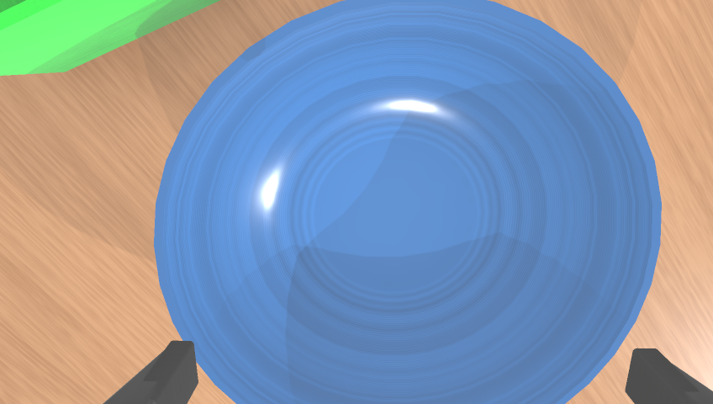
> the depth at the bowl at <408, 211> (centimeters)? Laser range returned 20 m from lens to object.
Roughly 20.4 cm. The 20 m figure must have the wrong number or unit.
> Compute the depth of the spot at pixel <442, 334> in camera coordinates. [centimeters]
around 21.3 cm
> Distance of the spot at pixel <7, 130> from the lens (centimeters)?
around 19.6 cm
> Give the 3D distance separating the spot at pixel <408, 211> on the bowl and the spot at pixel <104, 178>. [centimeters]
around 13.7 cm
